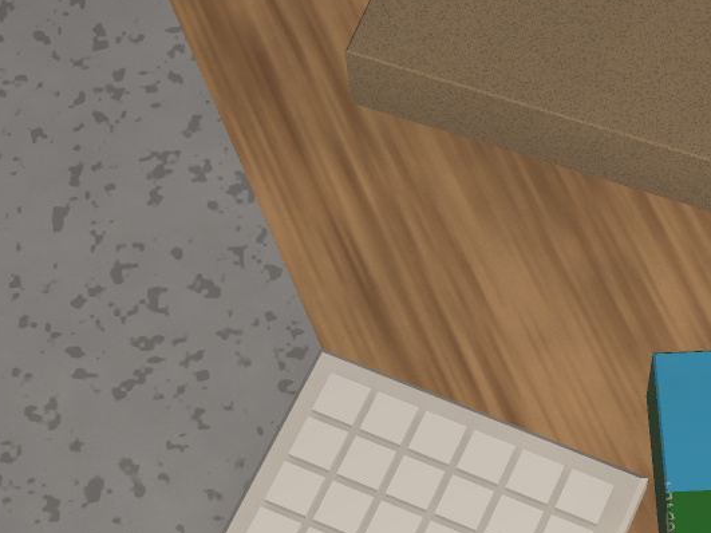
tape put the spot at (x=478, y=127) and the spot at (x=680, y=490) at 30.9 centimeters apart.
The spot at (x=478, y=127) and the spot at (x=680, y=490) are 30.9 centimeters apart.
